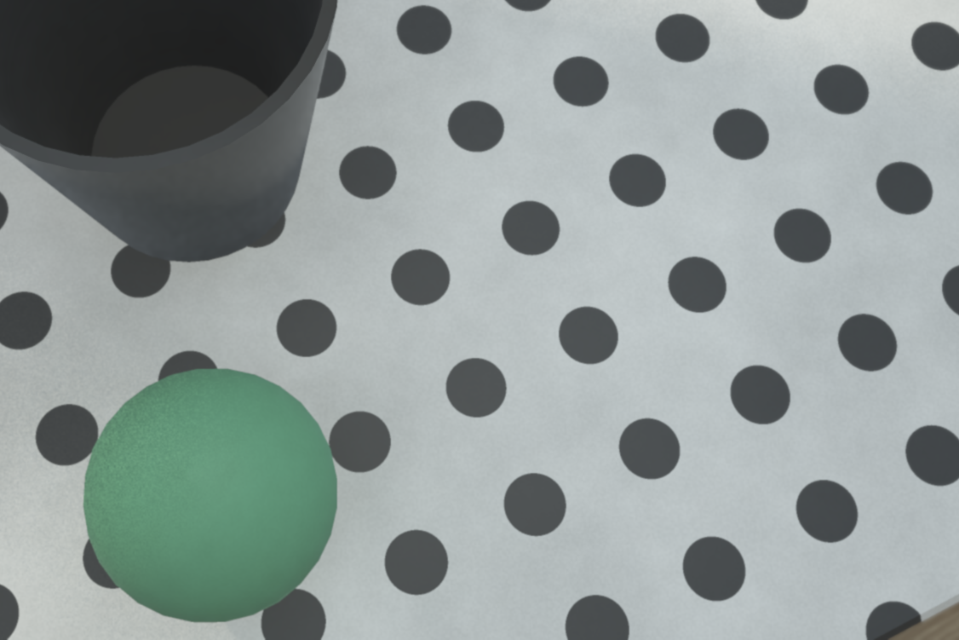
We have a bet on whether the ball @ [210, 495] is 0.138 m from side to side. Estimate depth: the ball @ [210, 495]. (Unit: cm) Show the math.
Real span ≈ 5.4 cm
Edges: (83, 495), (336, 495)
Apparent span = 336 - 83 = 253 px
Focal length ≈ 1130 px
Depth = focal length · real span / apparent span = 1130 · 5.4 / 253 = 24.1 cm
